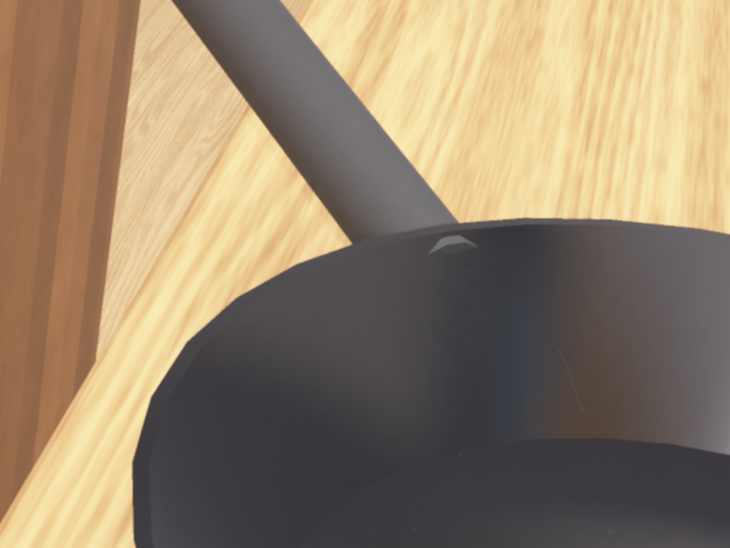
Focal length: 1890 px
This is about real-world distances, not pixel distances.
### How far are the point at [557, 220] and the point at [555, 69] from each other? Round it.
21 centimetres

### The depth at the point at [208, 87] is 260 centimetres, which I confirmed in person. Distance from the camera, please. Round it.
260 centimetres

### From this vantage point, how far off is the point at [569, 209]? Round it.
50 centimetres

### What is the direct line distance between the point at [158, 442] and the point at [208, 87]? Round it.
232 centimetres

